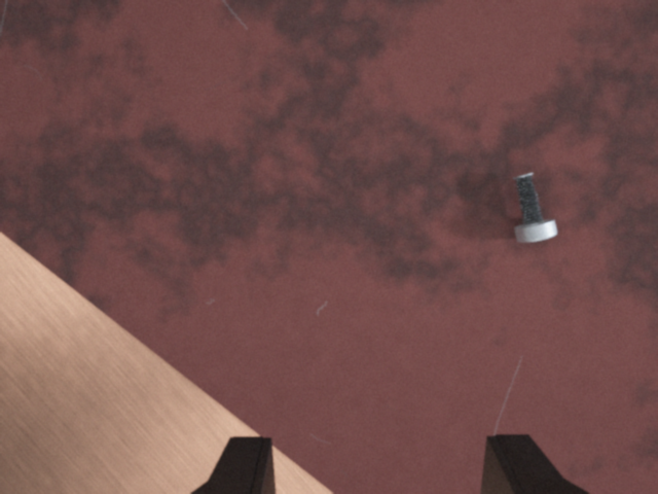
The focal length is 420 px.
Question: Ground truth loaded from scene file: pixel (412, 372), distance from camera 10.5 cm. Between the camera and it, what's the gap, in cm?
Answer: 10.5 cm

